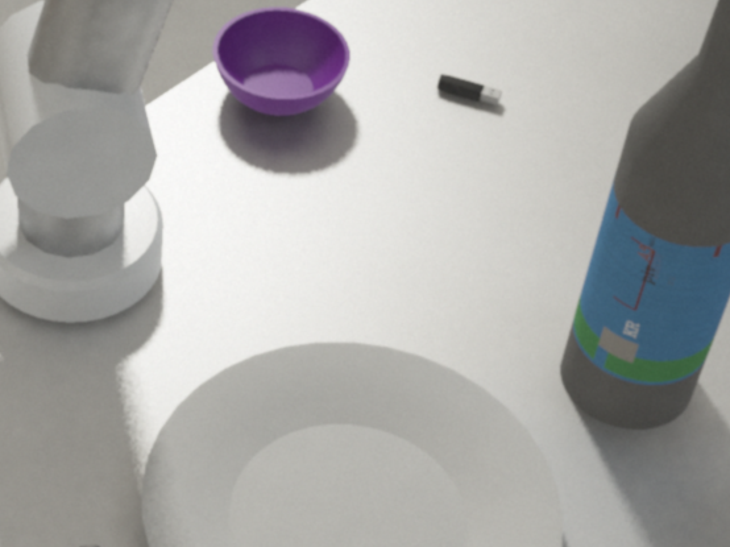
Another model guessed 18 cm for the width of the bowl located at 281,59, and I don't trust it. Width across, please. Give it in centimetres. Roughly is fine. 9 cm.
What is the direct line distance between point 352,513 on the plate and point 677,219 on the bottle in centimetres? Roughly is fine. 23 cm.
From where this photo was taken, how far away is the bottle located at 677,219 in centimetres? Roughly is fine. 97 cm.
